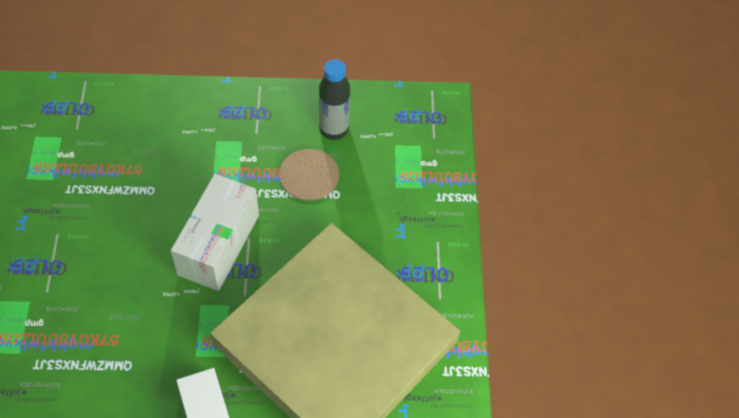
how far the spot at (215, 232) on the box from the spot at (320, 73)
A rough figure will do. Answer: 4 ft.
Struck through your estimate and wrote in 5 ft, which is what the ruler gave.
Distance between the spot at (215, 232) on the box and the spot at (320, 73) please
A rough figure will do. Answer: 5 ft.
